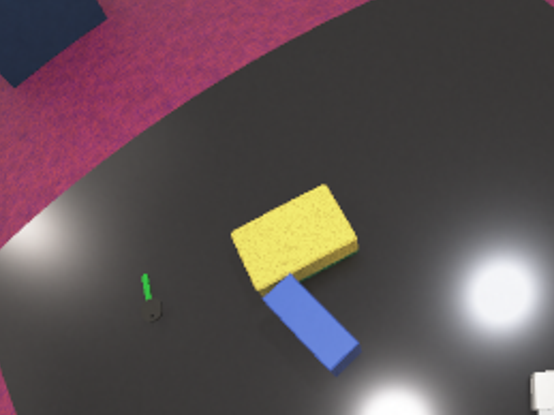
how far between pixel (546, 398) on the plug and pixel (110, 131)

1900 mm.

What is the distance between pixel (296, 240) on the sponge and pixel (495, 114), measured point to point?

264 mm.

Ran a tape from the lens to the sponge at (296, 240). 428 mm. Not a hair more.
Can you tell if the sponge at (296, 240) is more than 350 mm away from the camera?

Yes.

